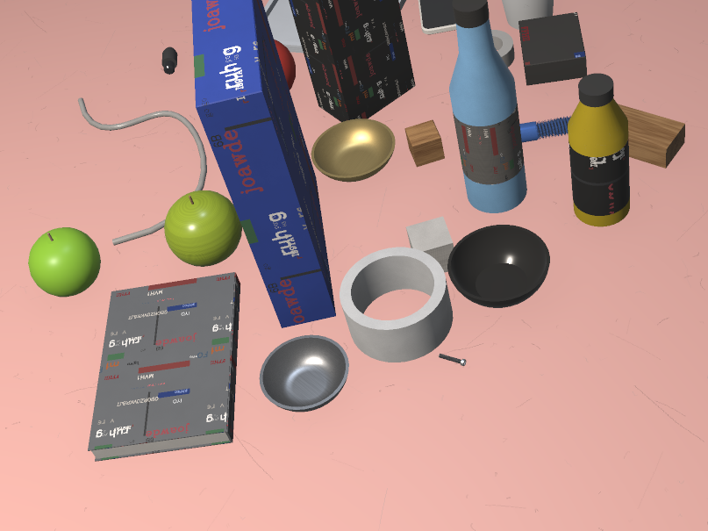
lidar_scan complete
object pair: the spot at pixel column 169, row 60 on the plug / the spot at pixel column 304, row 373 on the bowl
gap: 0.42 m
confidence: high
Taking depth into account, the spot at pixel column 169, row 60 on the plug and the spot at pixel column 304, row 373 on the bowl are 0.42 m apart.
